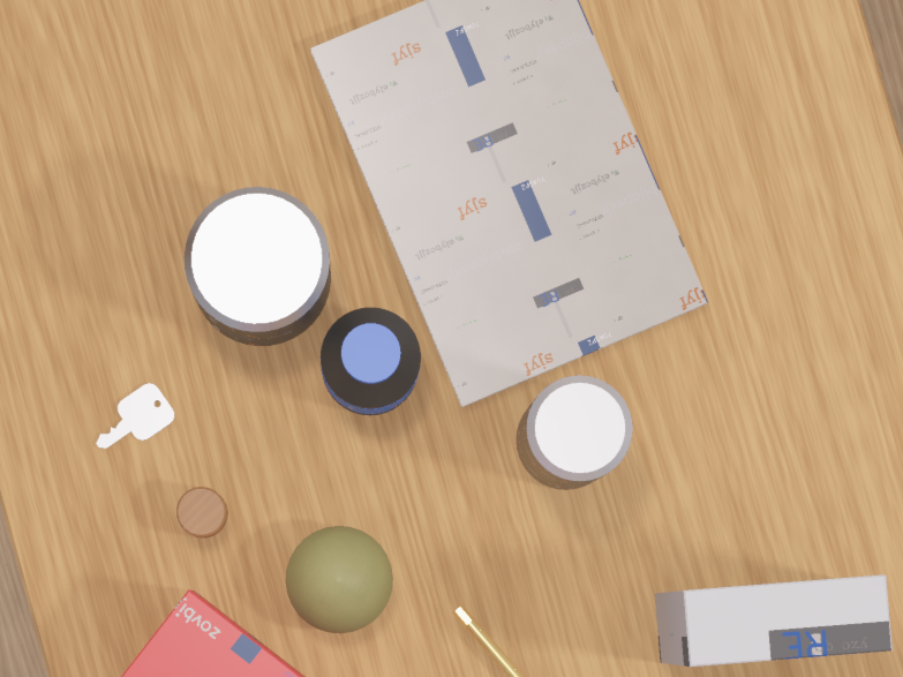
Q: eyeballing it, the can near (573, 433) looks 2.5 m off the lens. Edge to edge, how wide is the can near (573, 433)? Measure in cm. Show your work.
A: Depth ≈ 191.5 cm
Opposite edges: (537, 396), (611, 470)
Size in the image = √((611 - 537)² + (470 - 396)²) = 105 px
Focal length ≈ 3830 px
Physical size = depth · size in the image / focal length = 191.5 · 105 / 3830 = 5.2 cm
